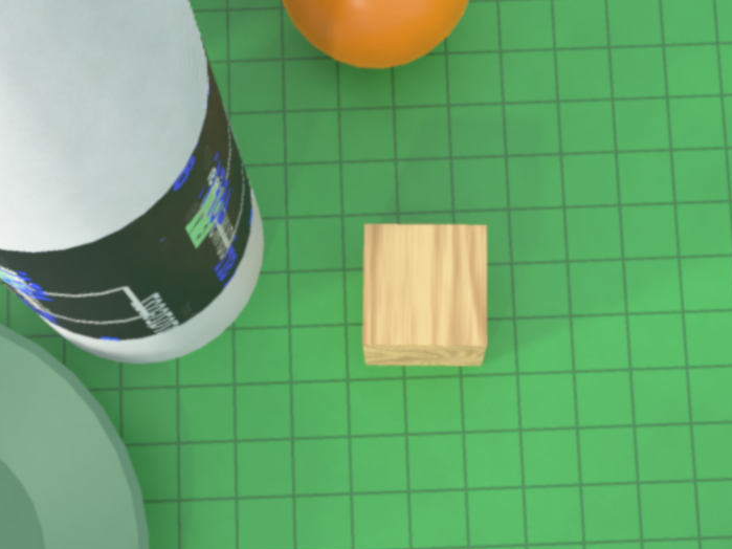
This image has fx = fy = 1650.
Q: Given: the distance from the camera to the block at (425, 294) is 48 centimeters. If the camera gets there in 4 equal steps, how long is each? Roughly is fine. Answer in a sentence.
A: That would be 12 centimeters.
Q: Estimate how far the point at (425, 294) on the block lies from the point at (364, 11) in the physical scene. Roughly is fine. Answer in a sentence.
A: I get 9 centimeters.
